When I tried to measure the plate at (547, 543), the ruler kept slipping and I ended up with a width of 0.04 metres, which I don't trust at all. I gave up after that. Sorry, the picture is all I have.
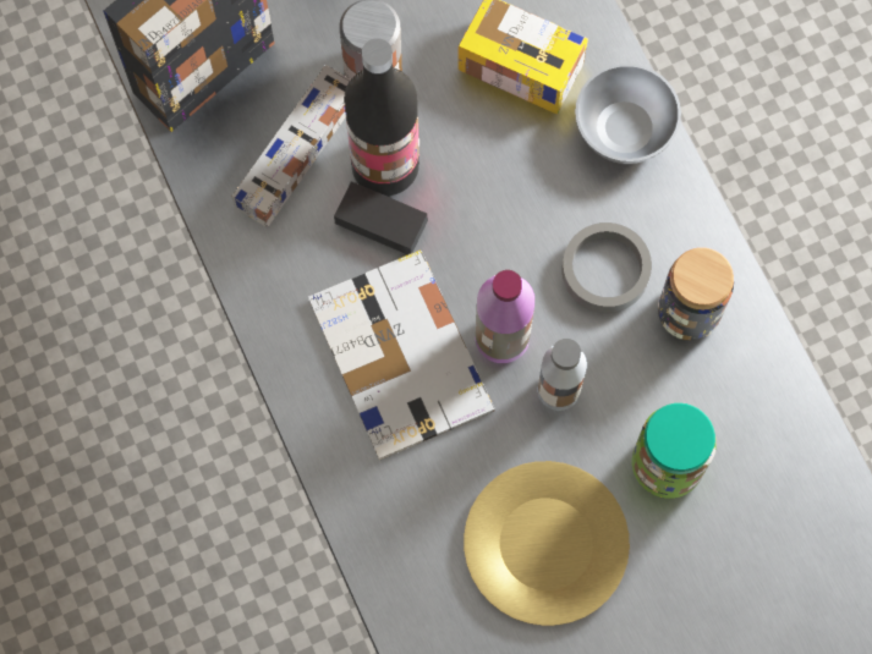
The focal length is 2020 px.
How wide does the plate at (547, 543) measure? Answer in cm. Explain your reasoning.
Depth ≈ 211.4 cm
Endpoints: (488, 484), (605, 601)
Apparent span = sqrt((605 - 488)^2 + (601 - 484)^2) = 165 px
Physical span = depth * apparent span / focal length = 211.4 * 165 / 2020 = 17.3 cm
